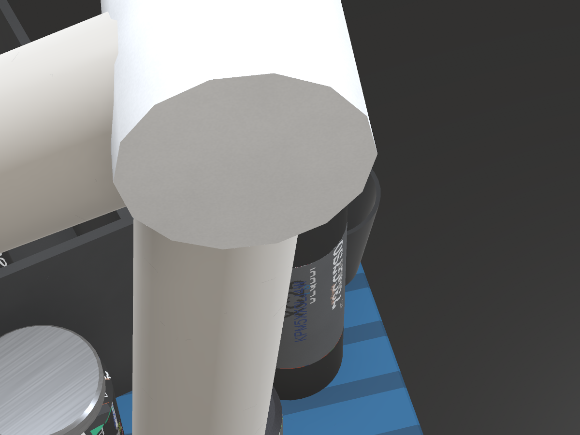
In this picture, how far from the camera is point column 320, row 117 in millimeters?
320 millimetres
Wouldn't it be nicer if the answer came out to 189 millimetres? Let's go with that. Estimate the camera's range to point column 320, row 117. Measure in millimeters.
320 millimetres
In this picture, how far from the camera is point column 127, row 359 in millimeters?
834 millimetres
